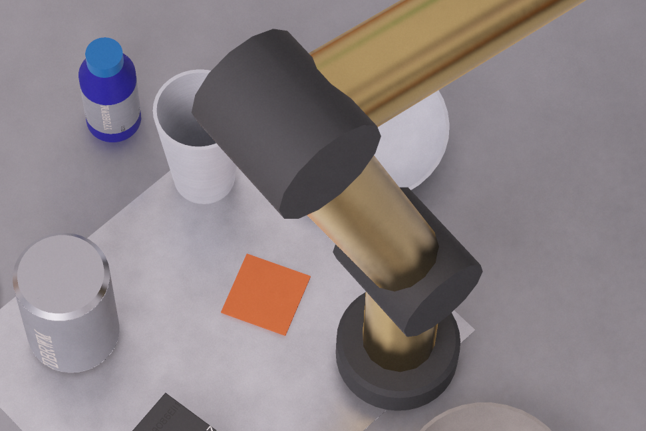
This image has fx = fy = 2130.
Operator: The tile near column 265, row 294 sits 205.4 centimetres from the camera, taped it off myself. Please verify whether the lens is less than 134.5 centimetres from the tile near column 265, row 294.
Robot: no
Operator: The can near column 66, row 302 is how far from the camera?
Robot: 190.7 centimetres
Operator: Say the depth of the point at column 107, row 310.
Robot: 194.6 centimetres
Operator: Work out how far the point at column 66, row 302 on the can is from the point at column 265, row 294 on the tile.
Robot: 22.8 centimetres
